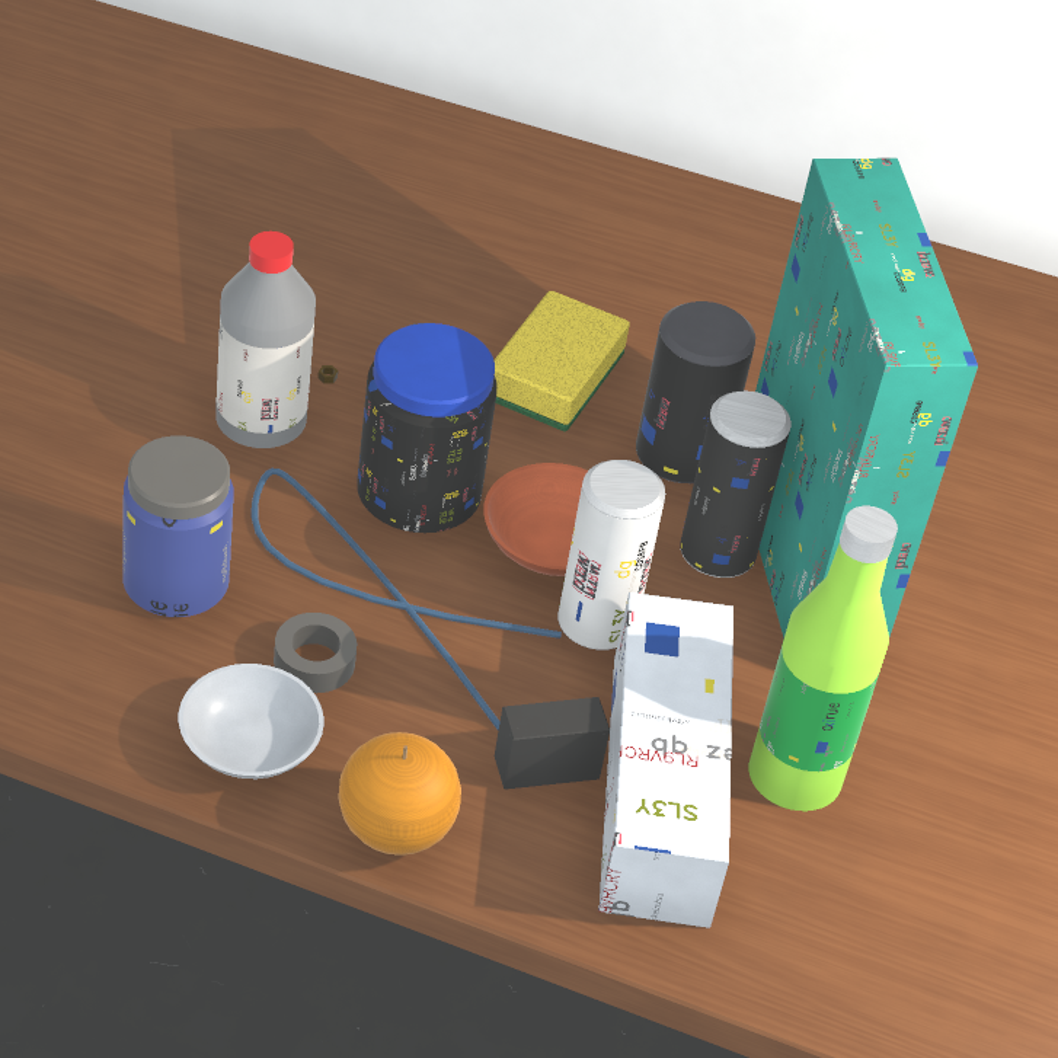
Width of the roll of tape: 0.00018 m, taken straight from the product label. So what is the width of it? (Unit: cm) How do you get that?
0.00018 m can't be right, so I'll go by the picture.
Distance ≈ 168.4 cm
Endpoints: (274, 652), (355, 652)
Span in pixels = 355 - 274 = 81 px
Focal length ≈ 2570 px
Real span = distance · span in pixels / focal length = 168.4 · 81 / 2570 = 5.3 cm
